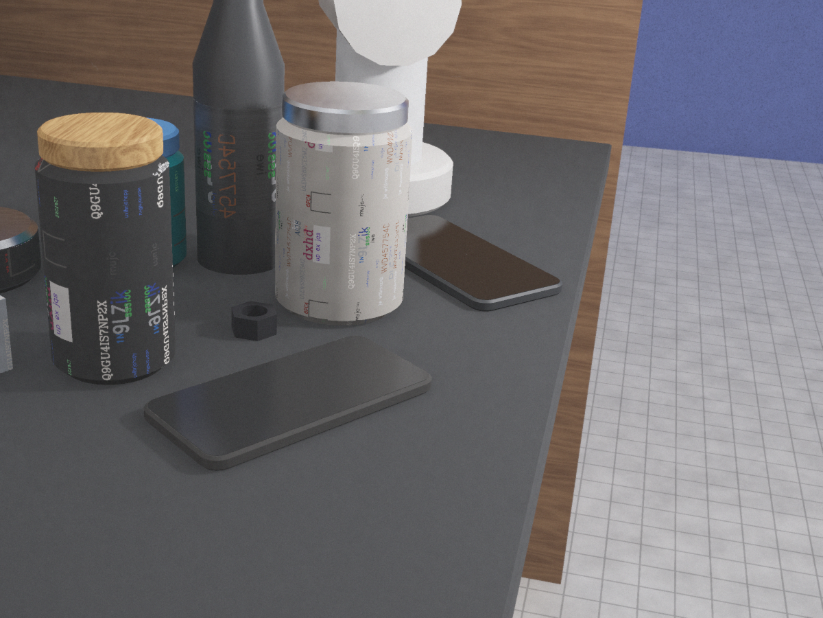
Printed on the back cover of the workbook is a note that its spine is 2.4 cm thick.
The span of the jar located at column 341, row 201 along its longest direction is 15 cm.
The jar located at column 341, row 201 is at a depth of 64 cm.
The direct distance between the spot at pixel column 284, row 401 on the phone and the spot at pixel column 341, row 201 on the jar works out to 13 cm.
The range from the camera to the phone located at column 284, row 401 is 57 cm.
